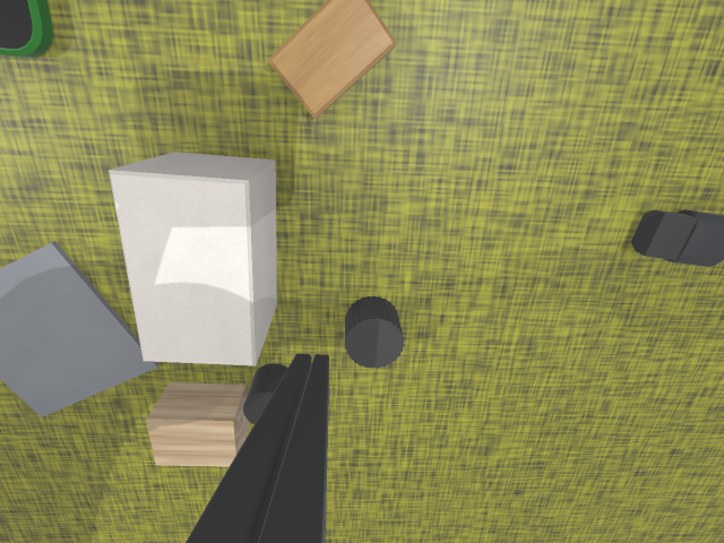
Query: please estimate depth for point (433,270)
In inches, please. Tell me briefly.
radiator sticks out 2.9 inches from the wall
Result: 6.9 inches or so.
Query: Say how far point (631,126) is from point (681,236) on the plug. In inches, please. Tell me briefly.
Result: Estimated: 2 inches.
